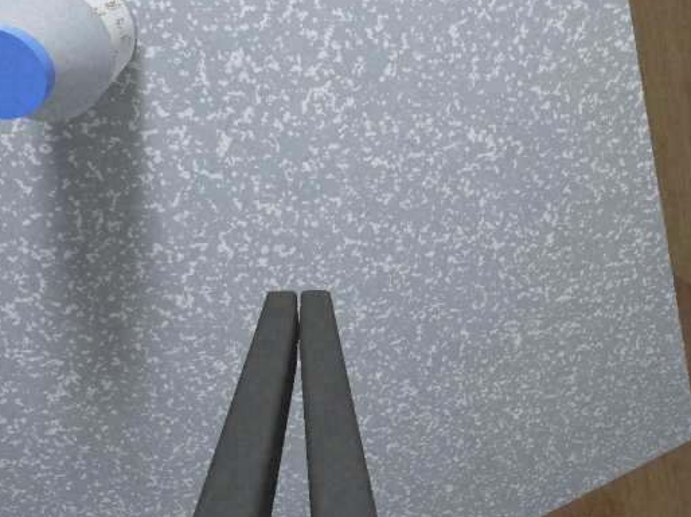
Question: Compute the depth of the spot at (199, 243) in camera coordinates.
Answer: The spot at (199, 243) has a depth from the camera of 16 in.

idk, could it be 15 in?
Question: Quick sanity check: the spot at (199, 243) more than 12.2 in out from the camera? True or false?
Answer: true

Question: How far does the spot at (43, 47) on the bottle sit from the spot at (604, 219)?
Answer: As the crow flies, the spot at (43, 47) on the bottle to the spot at (604, 219) is 17.3 in.

